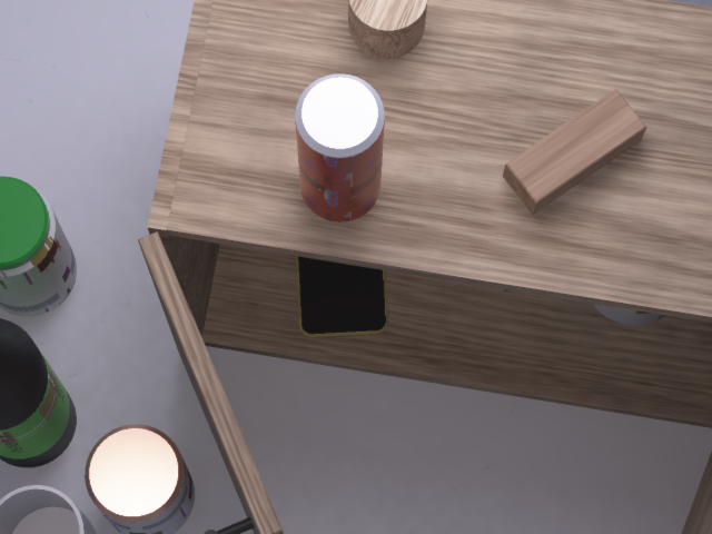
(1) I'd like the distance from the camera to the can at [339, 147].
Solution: 1088 millimeters
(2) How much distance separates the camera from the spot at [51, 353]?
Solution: 1513 millimeters
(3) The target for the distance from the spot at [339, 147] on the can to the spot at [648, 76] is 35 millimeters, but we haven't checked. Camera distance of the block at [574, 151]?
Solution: 1202 millimeters
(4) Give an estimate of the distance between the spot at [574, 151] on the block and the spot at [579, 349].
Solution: 335 millimeters
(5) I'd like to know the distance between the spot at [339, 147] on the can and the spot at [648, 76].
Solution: 266 millimeters
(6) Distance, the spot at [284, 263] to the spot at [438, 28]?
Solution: 331 millimeters
